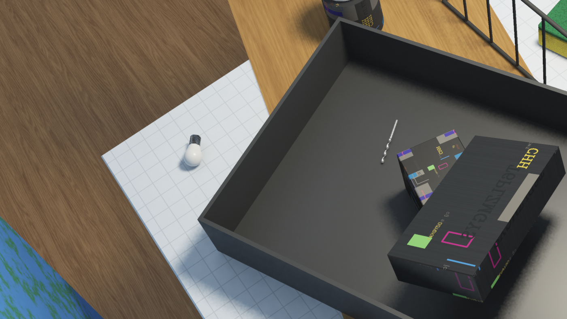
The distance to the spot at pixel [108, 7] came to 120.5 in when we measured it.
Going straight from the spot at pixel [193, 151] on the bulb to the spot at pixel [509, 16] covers 21.7 in.
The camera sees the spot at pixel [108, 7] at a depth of 120.5 in.
